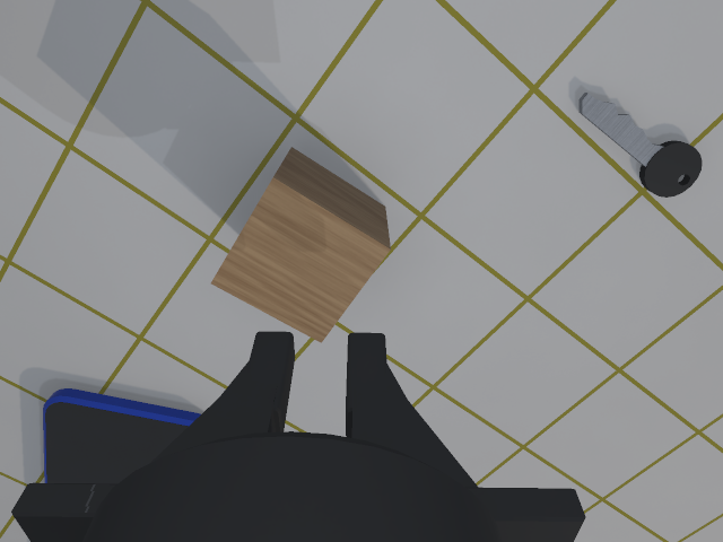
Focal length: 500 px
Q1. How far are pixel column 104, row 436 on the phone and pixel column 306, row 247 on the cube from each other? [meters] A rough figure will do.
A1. 0.15 m

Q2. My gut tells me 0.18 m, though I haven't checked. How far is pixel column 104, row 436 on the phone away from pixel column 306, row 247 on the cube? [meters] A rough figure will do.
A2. 0.15 m

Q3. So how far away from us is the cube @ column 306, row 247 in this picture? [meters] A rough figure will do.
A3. 0.15 m

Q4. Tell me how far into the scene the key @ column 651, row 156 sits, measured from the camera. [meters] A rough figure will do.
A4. 0.17 m

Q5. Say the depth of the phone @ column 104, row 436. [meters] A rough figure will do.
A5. 0.22 m

